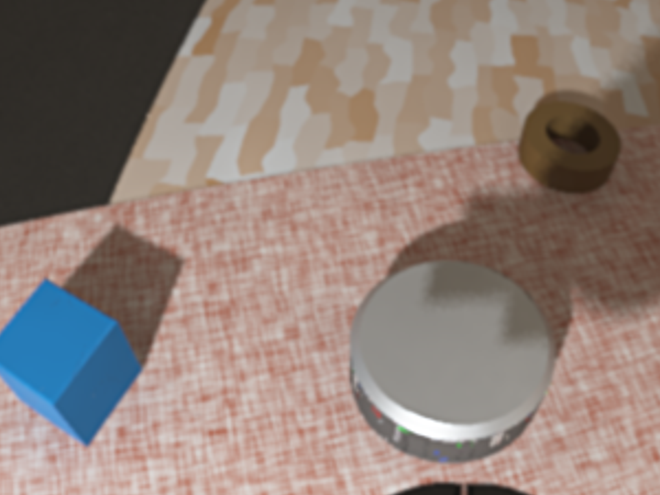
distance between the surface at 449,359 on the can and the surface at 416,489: 12cm.
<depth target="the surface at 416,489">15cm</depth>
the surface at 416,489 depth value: 15cm.
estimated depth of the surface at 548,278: 33cm.
